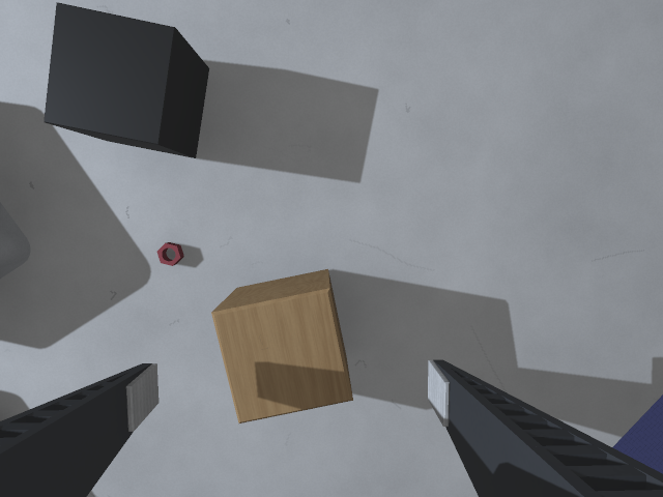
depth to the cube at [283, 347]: 141 millimeters
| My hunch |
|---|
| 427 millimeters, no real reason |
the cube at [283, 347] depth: 141 millimeters
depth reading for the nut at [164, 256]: 177 millimeters
